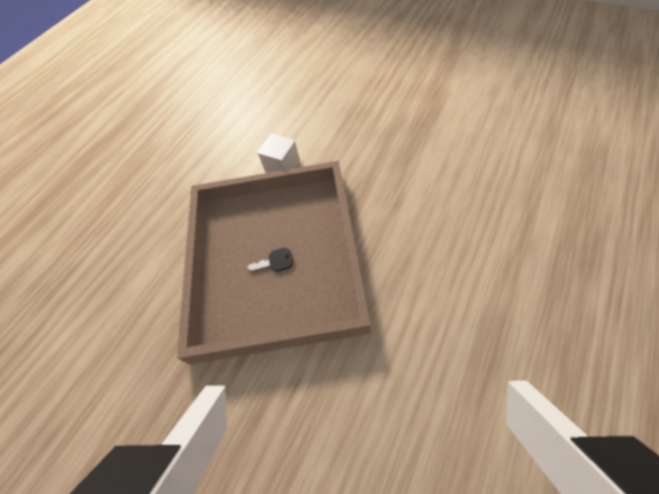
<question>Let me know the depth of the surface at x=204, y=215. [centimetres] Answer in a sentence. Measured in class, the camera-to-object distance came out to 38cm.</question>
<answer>That's 38cm.</answer>
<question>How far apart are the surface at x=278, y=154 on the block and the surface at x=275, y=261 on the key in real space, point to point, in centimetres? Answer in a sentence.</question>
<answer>I get 11.4cm.</answer>
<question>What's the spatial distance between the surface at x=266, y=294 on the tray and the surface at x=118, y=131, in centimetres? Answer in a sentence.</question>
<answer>It comes to 31.4cm.</answer>
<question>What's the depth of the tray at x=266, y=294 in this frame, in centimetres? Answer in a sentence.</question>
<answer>It's 32.5cm away.</answer>
